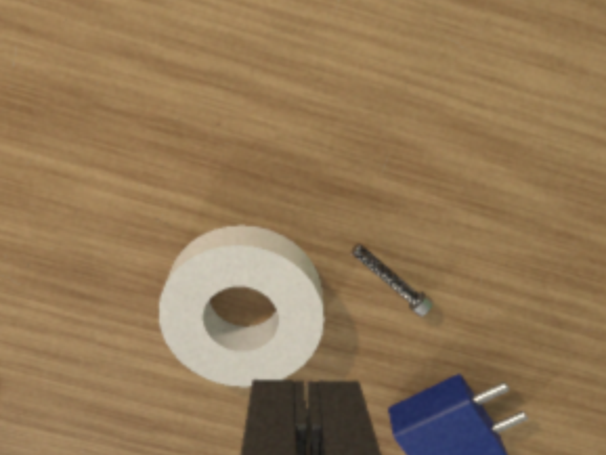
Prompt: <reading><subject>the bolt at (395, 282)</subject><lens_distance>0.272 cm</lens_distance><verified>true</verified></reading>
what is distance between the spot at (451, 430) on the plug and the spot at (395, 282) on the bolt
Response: 0.072 metres

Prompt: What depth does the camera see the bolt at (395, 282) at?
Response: Roughly 0.272 metres. The 0.272 cm figure must have the wrong number or unit.

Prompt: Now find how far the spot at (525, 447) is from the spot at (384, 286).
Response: 0.115 metres

